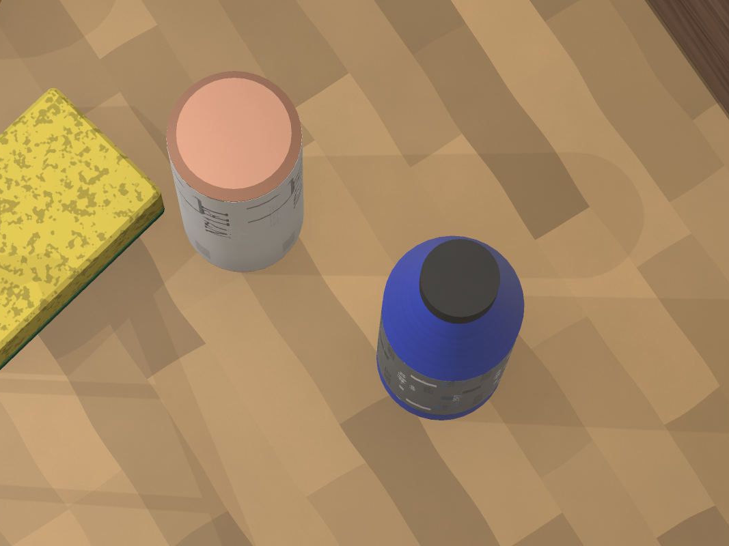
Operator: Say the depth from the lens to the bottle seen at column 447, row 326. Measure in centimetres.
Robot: 98.8 cm
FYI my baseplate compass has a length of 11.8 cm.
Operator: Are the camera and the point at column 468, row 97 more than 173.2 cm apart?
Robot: nope
